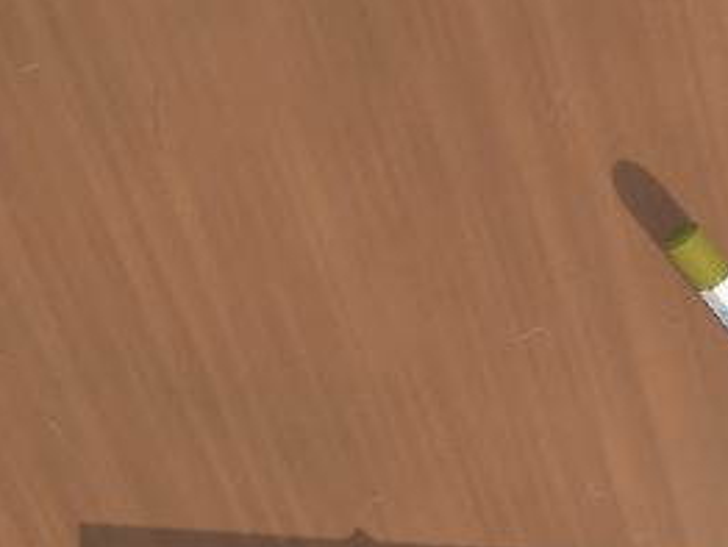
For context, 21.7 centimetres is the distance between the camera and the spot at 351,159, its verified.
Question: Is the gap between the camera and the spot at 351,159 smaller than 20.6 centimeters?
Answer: no

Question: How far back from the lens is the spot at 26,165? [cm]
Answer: 21.5 centimeters

